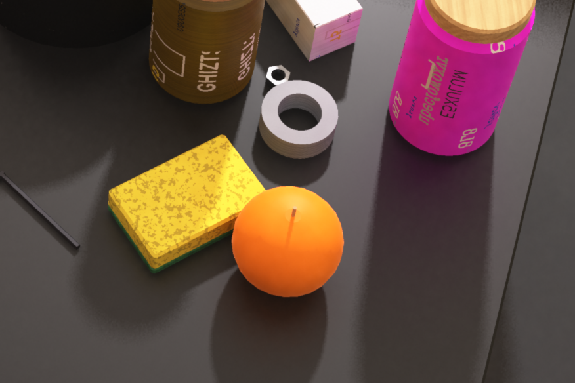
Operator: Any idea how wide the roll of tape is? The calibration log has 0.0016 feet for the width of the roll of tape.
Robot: Roughly 0.2 feet. The 0.0016 feet figure must have the wrong number or unit.
